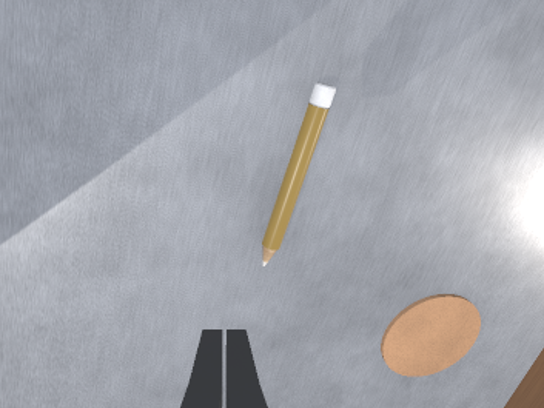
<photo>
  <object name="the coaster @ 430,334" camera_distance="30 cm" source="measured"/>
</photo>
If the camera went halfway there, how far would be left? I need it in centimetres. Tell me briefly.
That comes to 15 cm.
